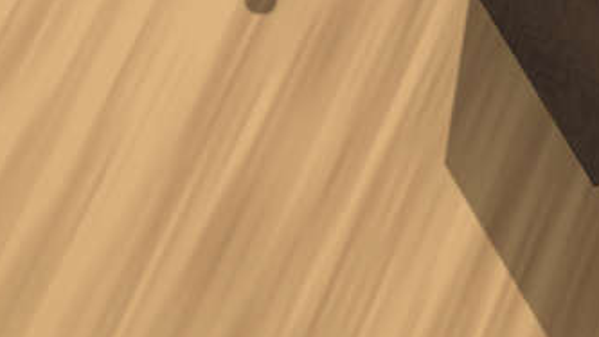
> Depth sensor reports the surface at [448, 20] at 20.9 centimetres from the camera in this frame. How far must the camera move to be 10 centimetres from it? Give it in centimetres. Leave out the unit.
10.9
